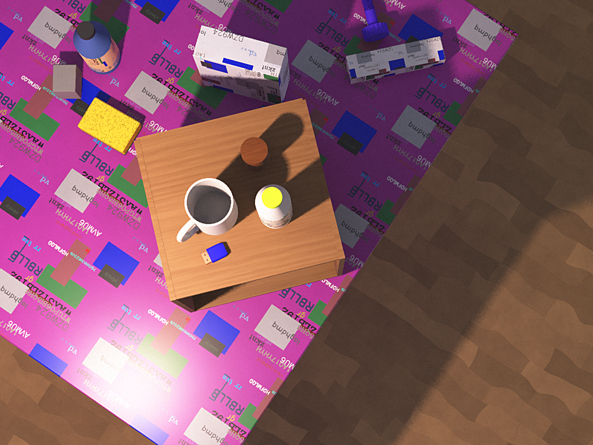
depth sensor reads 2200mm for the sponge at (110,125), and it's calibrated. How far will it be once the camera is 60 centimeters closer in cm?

160

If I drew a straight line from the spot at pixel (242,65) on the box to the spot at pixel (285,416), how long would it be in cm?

113

